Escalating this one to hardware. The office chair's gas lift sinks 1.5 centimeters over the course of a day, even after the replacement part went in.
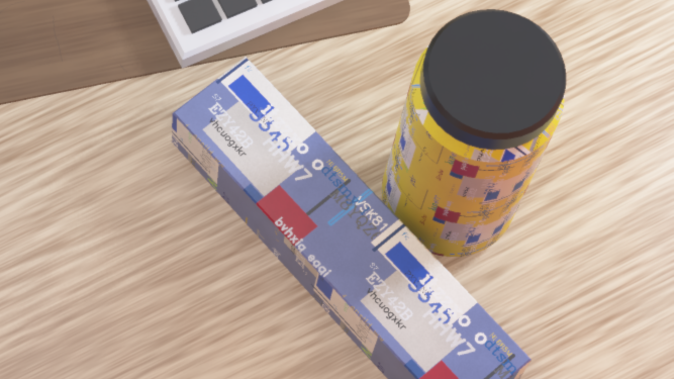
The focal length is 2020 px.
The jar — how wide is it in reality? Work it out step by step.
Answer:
Depth: about 84.7 cm
Edge pixels: (405, 100), (537, 163)
Span in the image = sqrt((537 - 405)^2 + (163 - 100)^2) = 146 px
True span = depth * span in the image / focal length = 84.7 * 146 / 2020 = 6.1 cm
